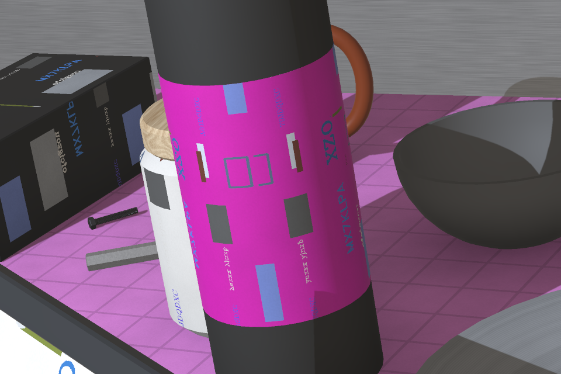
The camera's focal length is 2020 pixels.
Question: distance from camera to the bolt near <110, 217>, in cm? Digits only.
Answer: 112.7

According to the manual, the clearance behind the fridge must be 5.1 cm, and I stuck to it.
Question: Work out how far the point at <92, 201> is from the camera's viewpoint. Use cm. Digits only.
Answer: 116.3

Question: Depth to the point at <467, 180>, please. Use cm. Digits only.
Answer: 105.8

